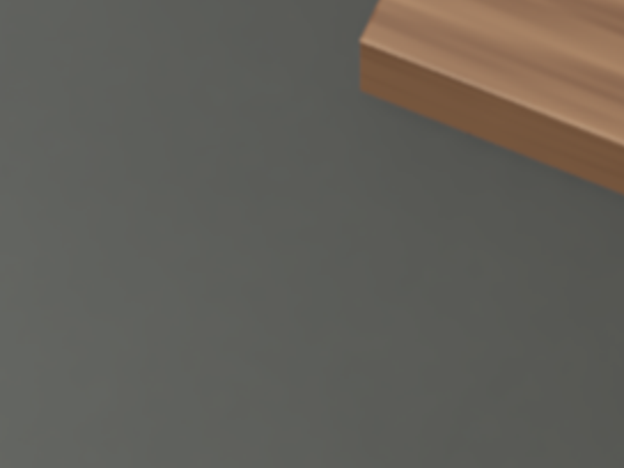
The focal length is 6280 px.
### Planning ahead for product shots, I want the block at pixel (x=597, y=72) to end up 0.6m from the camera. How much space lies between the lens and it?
The block at pixel (x=597, y=72) sits about 1.5m away.

